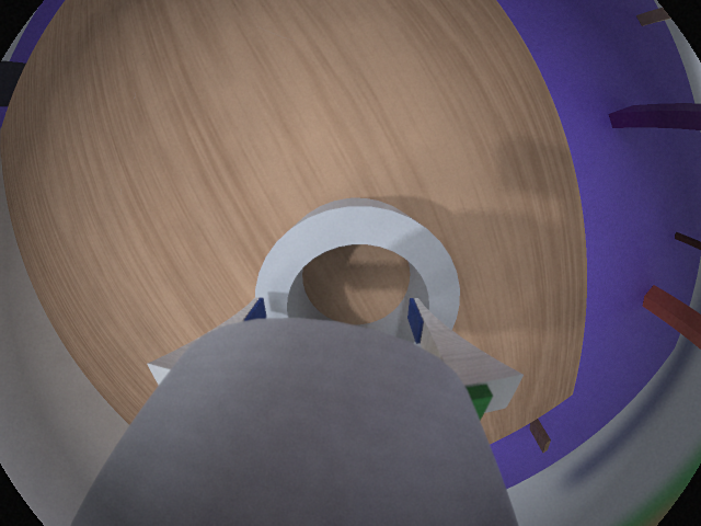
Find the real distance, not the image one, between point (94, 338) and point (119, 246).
Around 188 mm.

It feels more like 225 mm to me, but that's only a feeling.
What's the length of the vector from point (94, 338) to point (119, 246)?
Around 188 mm.

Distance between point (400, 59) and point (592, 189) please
Around 1390 mm.

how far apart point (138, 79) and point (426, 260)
Around 266 mm.

